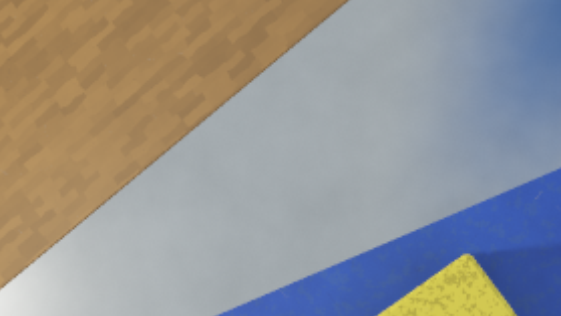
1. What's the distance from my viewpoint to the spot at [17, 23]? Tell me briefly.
Its depth is about 1475 mm.
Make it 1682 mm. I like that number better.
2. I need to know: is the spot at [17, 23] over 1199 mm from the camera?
yes
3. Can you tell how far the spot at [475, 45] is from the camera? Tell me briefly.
The spot at [475, 45] sits about 321 mm away.
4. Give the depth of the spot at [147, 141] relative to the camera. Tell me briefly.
Somewhere near 1346 mm.
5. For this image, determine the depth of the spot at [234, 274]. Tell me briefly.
About 338 mm.
